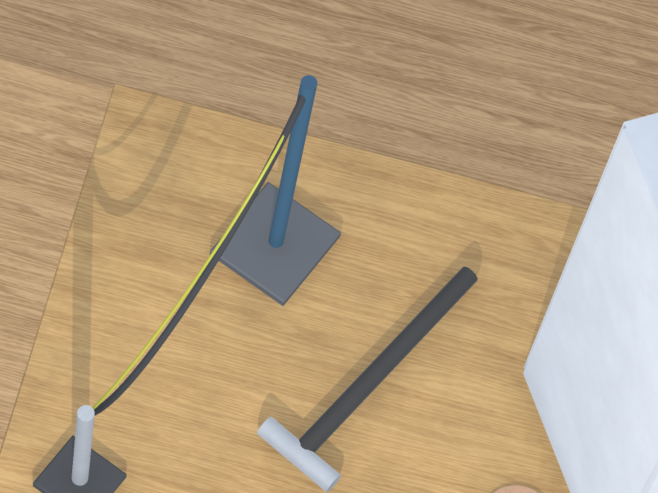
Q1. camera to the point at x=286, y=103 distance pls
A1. It's roughly 16.5 feet from the lens.

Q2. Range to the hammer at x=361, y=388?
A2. Roughly 12.7 feet.

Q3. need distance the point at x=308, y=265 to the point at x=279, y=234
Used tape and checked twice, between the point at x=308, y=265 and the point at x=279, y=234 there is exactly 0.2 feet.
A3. It comes to 0.2 feet.

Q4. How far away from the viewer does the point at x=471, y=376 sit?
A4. It's 13 feet away.

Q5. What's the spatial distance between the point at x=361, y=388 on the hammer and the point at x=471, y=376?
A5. I get 0.5 feet.

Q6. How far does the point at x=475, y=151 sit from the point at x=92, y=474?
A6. It comes to 4.6 feet.

